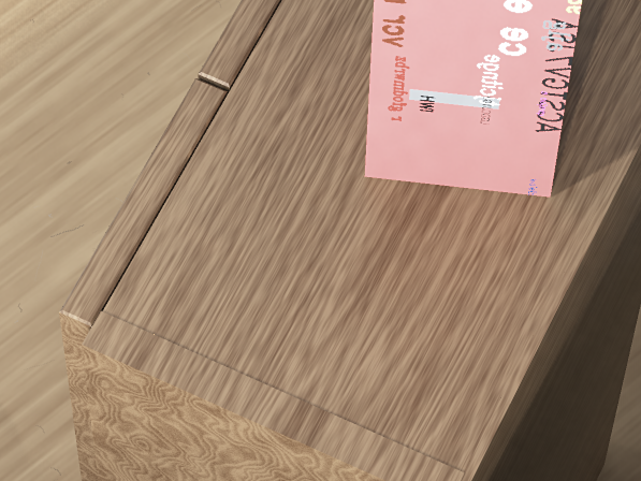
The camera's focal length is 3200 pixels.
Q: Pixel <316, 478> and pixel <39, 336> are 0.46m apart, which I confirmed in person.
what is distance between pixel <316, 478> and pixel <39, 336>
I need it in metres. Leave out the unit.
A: 0.46
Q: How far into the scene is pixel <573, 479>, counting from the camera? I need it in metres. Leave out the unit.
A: 1.37
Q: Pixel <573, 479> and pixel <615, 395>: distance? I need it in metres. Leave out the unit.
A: 0.05
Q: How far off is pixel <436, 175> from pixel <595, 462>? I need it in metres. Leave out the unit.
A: 0.38
